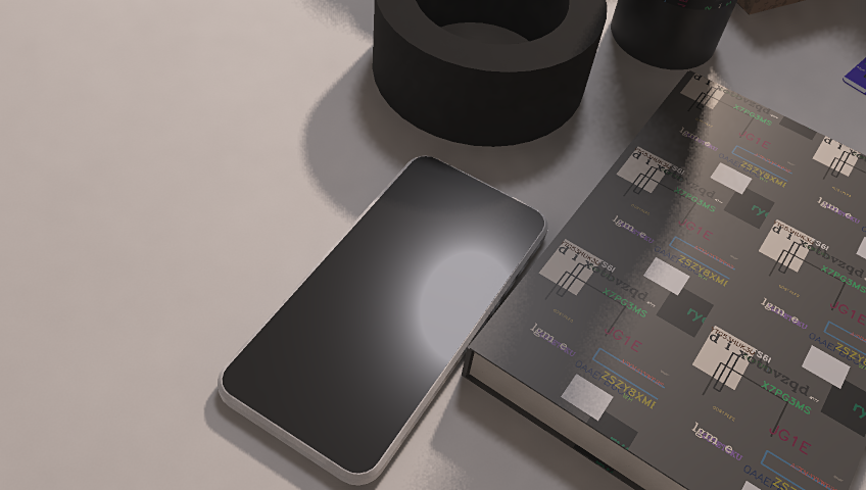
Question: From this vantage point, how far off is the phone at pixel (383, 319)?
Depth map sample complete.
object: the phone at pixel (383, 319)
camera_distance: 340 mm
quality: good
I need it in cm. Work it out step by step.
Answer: Distance from the camera = 34.0 cm (from the question)
Answer: 34.0 cm
